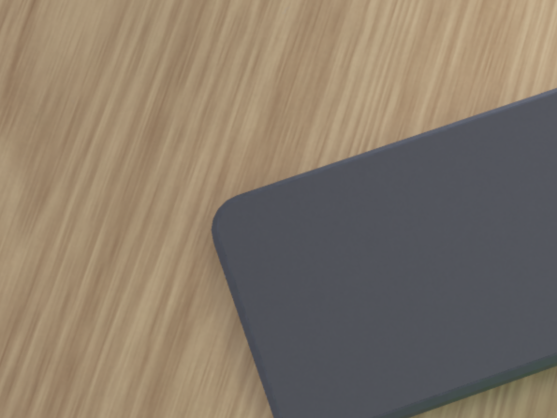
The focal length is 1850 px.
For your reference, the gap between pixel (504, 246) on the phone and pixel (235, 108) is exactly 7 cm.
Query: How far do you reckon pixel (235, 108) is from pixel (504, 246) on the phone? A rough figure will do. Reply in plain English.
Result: A string stretched from pixel (504, 246) on the phone to pixel (235, 108) would measure 7 cm.
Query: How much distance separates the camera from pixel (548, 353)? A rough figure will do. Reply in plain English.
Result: Along the camera's viewing axis, pixel (548, 353) is 40 cm out.
